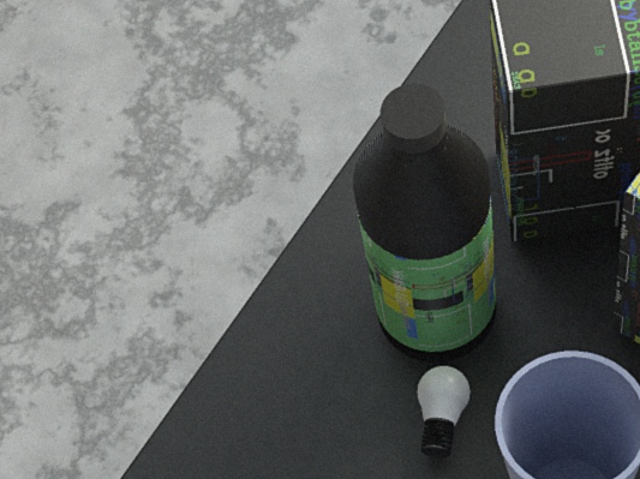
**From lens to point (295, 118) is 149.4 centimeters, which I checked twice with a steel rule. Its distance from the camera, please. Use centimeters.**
149.4 centimeters

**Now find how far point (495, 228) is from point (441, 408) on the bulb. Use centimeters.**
9.3 centimeters

